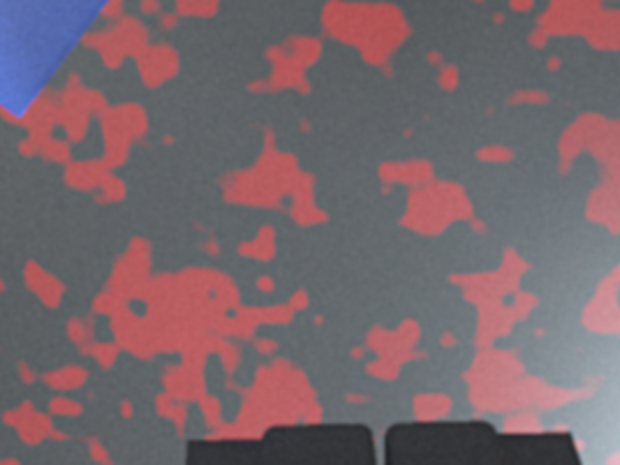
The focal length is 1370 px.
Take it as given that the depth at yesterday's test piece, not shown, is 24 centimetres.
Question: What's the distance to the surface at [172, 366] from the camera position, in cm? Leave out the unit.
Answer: 18.2

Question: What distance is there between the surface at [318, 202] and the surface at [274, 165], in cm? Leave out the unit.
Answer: 0.7

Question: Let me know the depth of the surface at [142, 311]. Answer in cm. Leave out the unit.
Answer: 17.8

